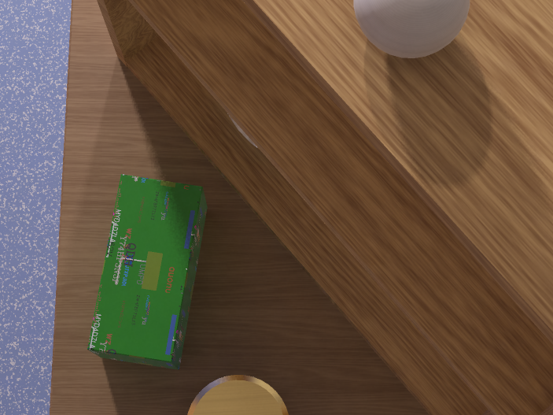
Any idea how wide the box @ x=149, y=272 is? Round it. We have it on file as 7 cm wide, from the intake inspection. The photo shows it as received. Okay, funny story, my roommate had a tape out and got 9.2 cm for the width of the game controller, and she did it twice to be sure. 7 cm
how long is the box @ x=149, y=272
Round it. about 14 cm
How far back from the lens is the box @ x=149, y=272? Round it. about 83 cm
